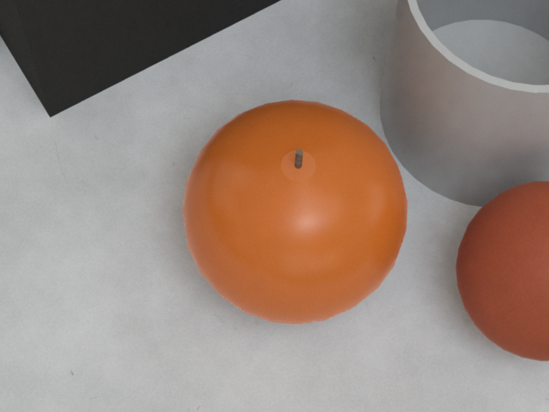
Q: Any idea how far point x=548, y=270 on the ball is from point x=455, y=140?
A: roughly 0.067 meters
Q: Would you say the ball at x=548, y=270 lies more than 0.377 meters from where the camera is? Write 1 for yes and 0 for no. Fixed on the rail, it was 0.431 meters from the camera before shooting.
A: 1.
